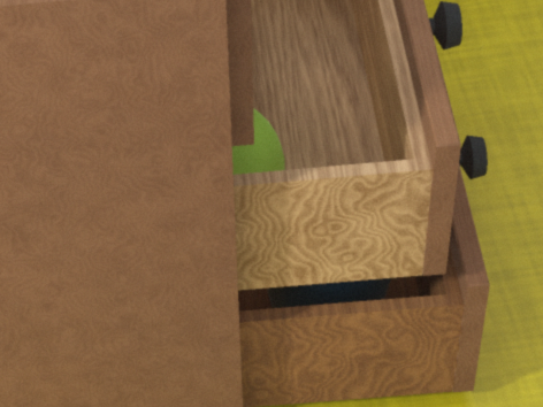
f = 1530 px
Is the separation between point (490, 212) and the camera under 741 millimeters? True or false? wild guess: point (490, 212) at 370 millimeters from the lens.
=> False.
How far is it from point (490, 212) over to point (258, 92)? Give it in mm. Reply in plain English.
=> ~193 millimeters
